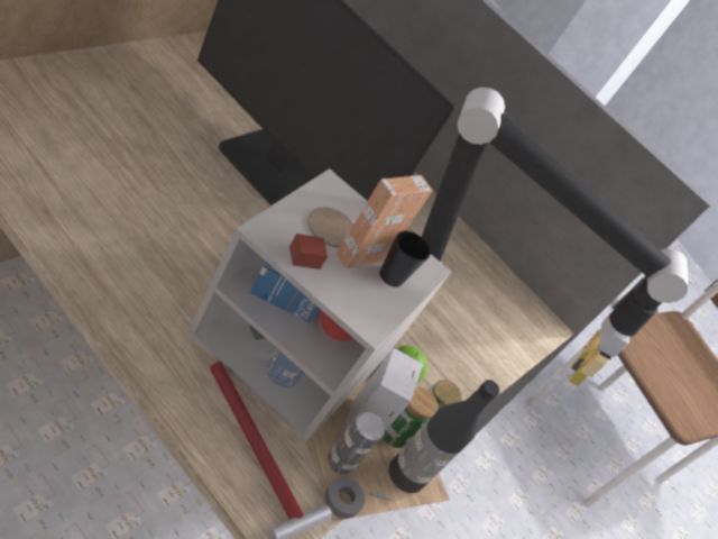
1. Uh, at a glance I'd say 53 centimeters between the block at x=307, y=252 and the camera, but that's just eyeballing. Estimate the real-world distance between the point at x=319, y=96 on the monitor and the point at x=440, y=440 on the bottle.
78 centimeters
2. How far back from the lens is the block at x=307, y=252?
127 centimeters
